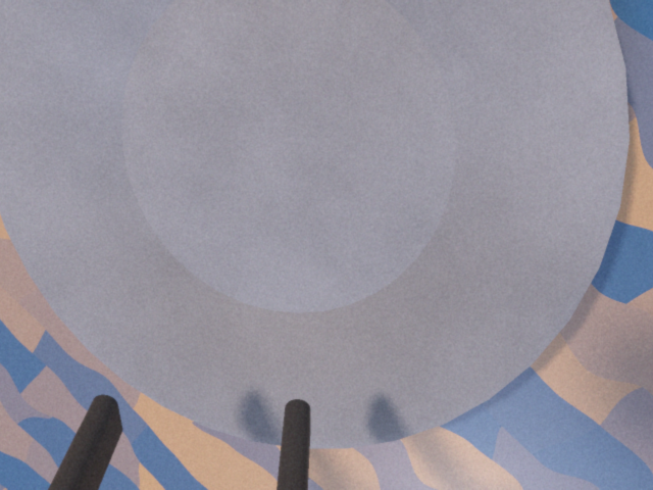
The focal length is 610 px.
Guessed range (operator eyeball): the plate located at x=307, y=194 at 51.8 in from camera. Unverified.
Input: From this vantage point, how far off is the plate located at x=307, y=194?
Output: around 6.6 in
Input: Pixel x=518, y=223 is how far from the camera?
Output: around 5.8 in
